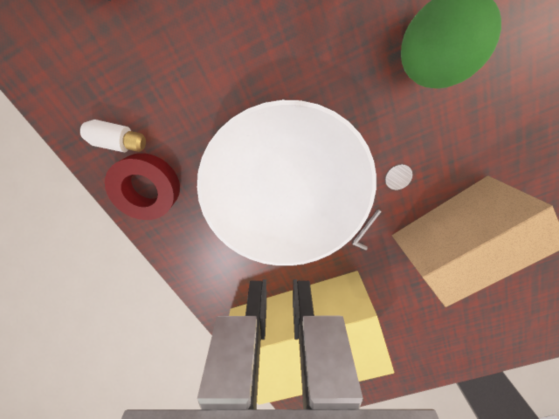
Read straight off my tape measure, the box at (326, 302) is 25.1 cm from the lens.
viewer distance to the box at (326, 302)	25.1 cm
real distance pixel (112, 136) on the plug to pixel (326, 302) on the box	22.7 cm
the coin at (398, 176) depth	22.3 cm
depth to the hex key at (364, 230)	24.5 cm
